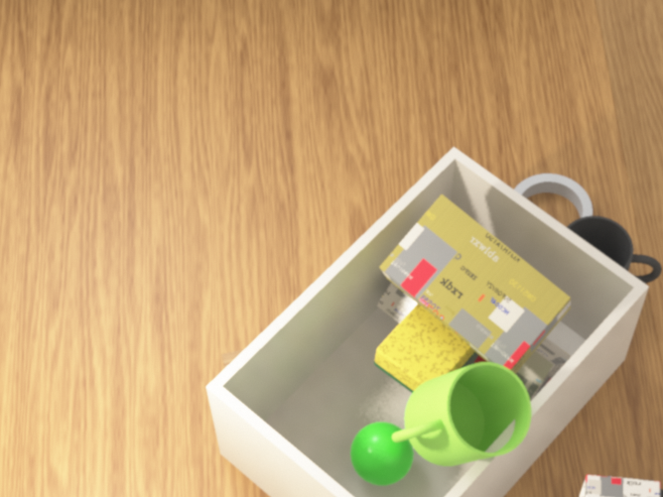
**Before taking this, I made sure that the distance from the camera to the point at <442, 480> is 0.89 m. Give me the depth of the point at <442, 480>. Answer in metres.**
0.89 meters

